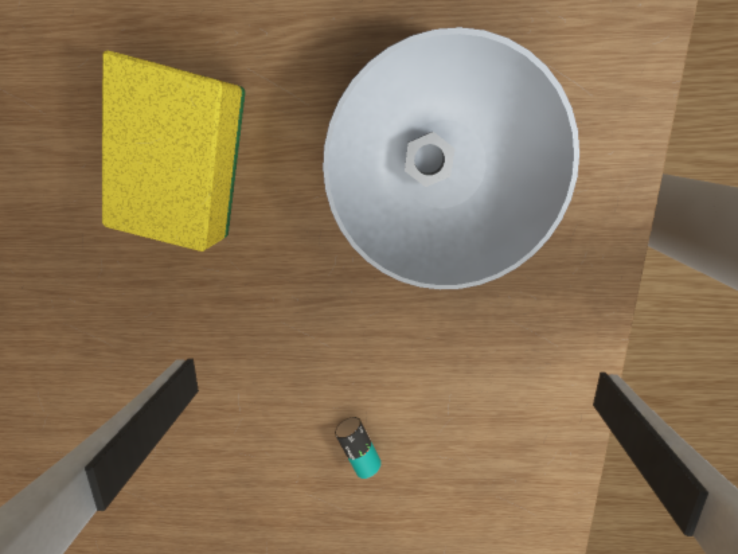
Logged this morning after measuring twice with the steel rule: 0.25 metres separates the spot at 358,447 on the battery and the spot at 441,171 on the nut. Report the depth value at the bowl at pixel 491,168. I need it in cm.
28.1 cm
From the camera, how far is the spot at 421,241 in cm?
29.3 cm
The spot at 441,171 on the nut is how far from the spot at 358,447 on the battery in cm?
25 cm
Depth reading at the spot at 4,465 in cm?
44.1 cm
